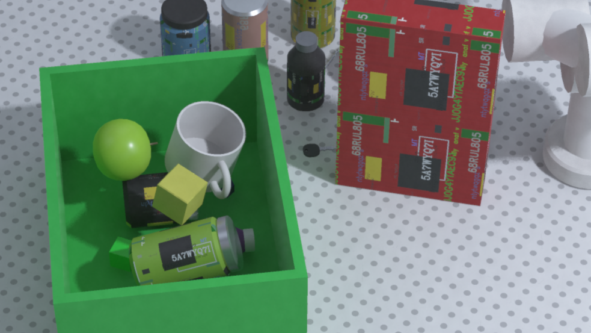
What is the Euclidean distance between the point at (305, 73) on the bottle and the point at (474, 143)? Approximately 28 cm
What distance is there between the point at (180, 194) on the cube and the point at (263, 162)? Approximately 22 cm
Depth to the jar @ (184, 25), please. Approximately 251 cm
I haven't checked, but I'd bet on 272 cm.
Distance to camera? Approximately 251 cm
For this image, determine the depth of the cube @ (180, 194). Approximately 222 cm
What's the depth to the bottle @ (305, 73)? Approximately 247 cm
